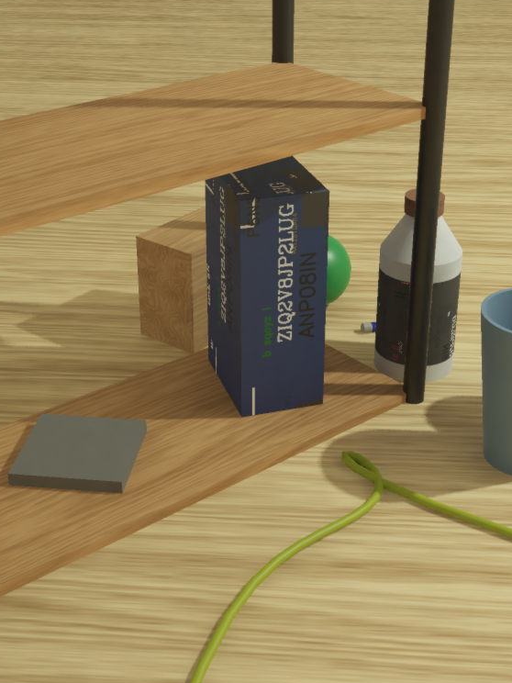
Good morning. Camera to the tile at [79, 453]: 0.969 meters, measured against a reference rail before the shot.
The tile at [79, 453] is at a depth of 0.969 meters.
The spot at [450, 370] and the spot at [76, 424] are 0.368 meters apart.
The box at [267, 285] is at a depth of 0.987 meters.
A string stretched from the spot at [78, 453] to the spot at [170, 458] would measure 0.077 meters.
